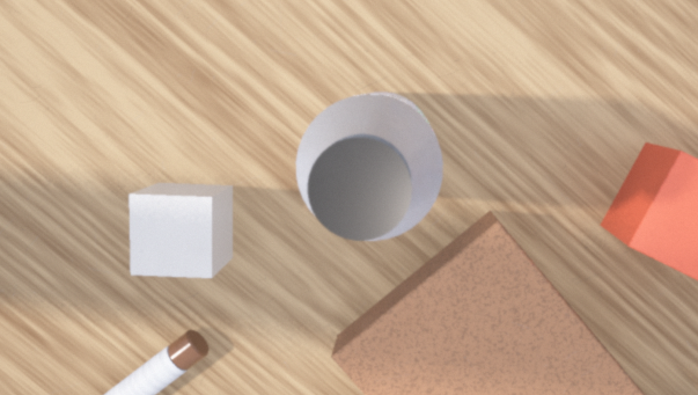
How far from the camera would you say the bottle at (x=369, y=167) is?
0.199 meters
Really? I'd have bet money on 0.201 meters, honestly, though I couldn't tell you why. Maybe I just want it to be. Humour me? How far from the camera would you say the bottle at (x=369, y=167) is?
0.199 meters
